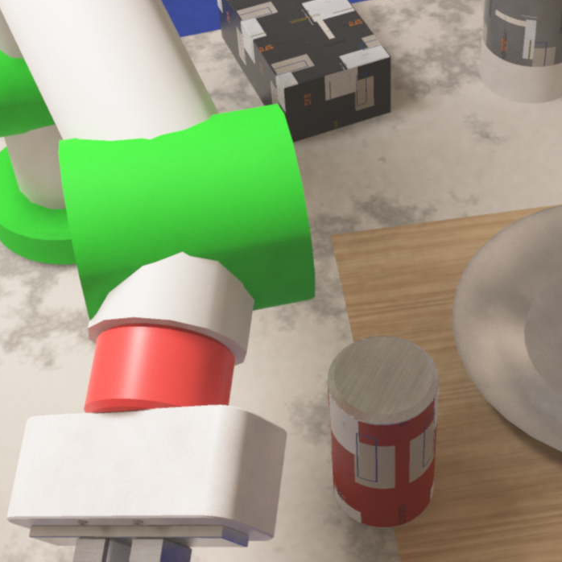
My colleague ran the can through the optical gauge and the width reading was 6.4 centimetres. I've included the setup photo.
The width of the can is 6.4 centimetres.
